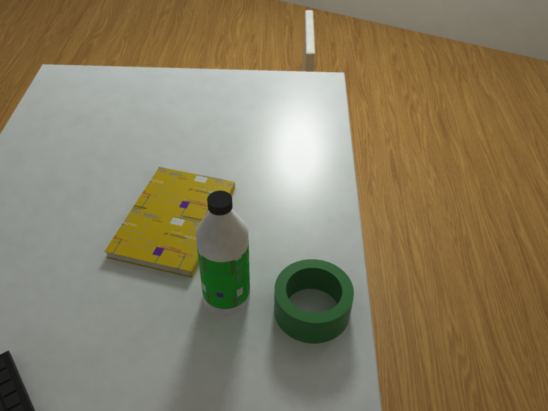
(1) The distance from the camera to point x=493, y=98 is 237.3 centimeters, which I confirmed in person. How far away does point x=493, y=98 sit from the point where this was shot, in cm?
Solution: 237.3 cm
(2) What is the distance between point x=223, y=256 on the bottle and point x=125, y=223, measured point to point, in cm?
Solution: About 25.8 cm
